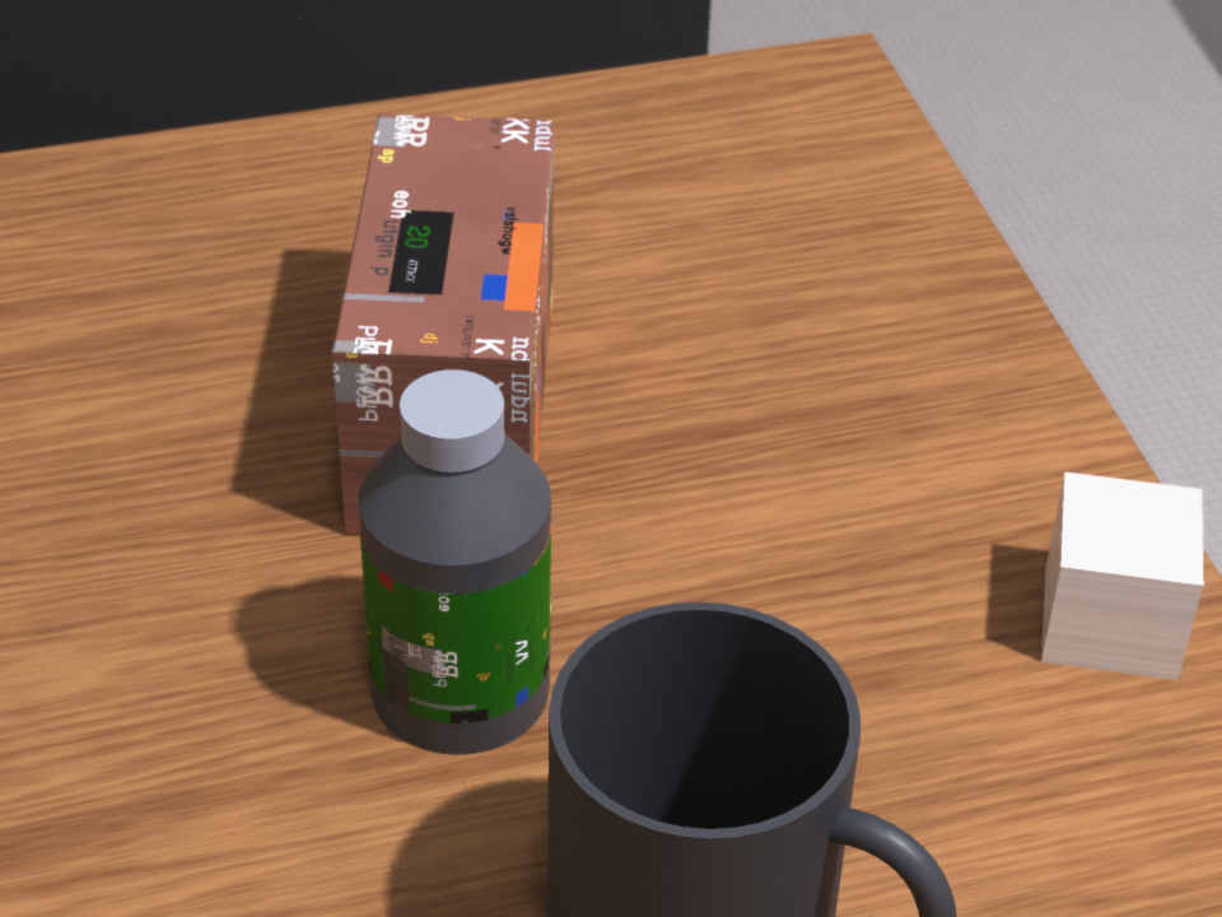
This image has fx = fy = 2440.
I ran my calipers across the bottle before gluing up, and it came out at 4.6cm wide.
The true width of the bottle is 4.6cm.
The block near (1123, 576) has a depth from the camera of 62.8cm.
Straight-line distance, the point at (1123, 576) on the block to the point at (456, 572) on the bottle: 17.5cm.
